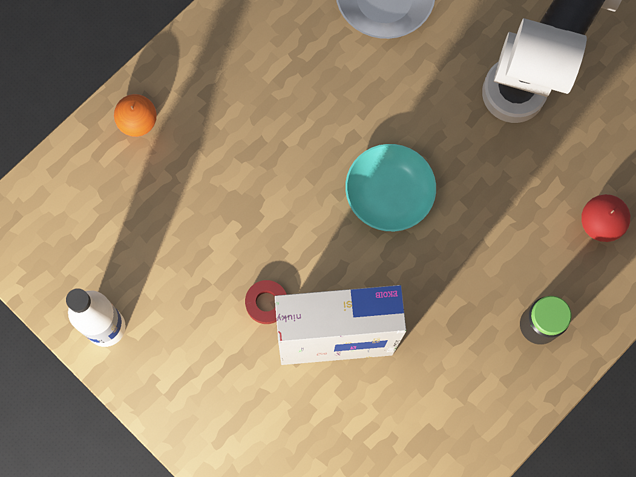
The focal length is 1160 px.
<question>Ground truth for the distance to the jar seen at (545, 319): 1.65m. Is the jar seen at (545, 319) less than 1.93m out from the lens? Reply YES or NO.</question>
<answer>YES.</answer>
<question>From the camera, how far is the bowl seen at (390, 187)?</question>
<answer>1.79m.</answer>
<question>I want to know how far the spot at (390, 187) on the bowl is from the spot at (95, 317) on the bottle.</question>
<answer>0.5m.</answer>
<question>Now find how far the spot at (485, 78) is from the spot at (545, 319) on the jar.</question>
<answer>0.4m.</answer>
